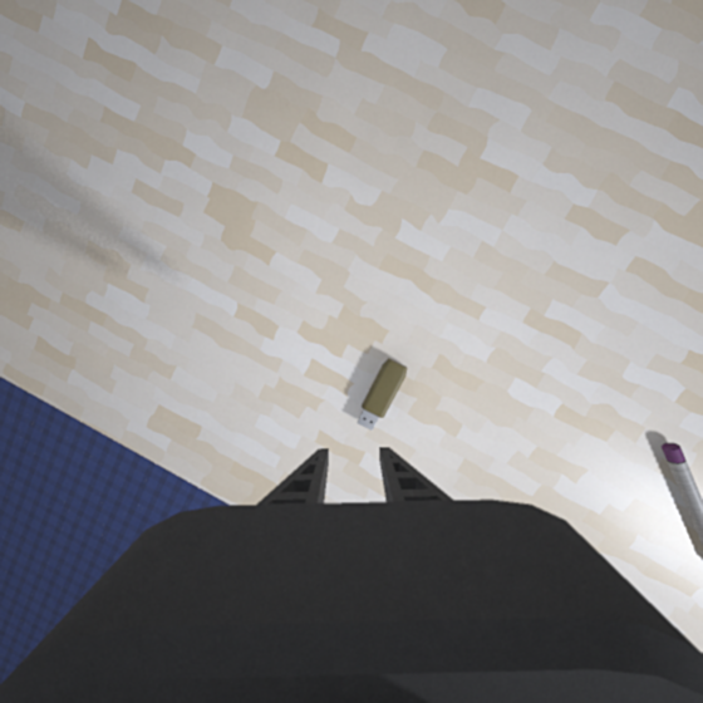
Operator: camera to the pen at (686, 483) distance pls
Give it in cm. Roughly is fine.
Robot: The camera is 19 cm from the pen at (686, 483).
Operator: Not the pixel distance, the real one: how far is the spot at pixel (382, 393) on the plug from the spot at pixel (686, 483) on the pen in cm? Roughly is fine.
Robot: Somewhere around 20 cm.
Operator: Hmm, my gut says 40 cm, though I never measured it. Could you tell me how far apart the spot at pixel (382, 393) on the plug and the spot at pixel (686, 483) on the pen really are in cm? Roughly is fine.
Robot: Roughly 20 cm in a straight line.
